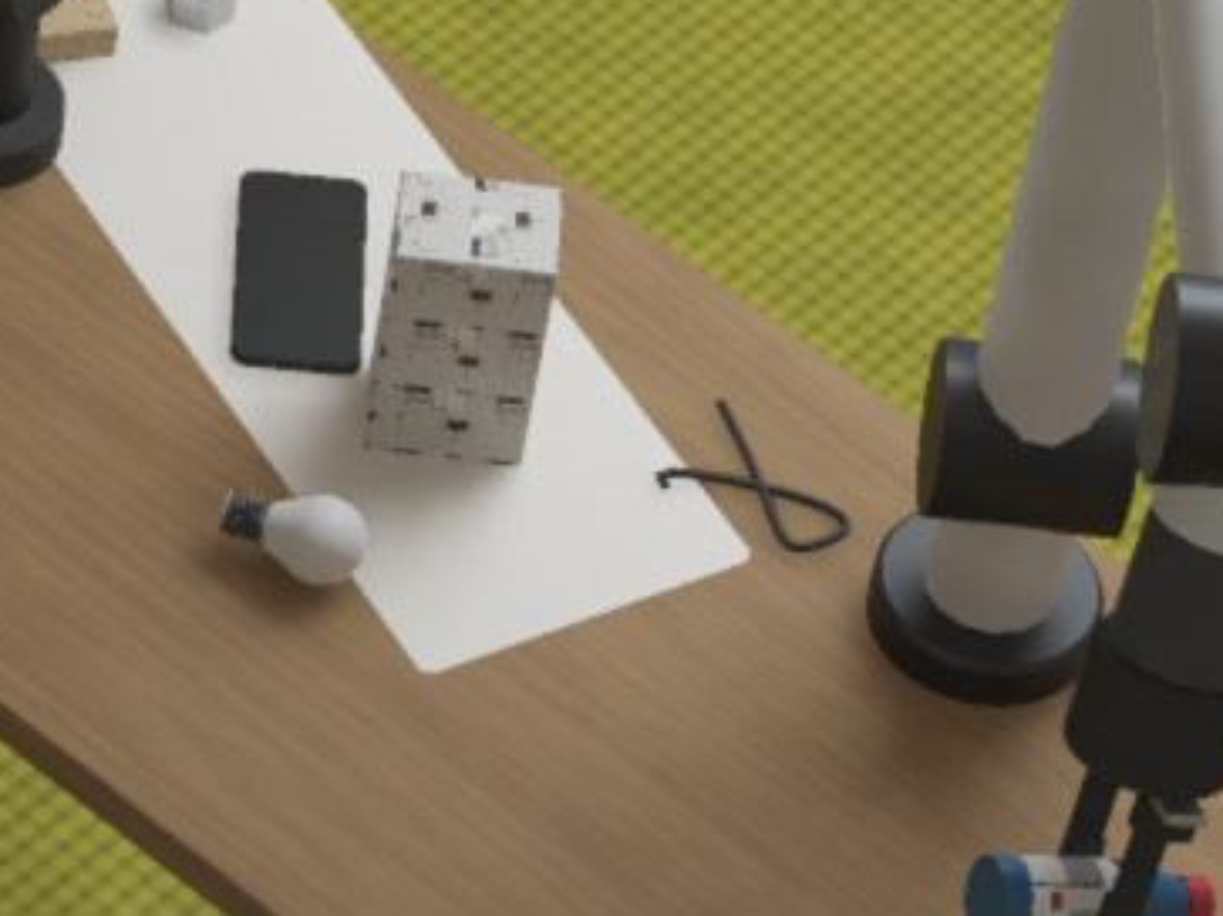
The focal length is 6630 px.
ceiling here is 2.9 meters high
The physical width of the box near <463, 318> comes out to 0.09 meters.
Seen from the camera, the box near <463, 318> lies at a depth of 3.66 meters.
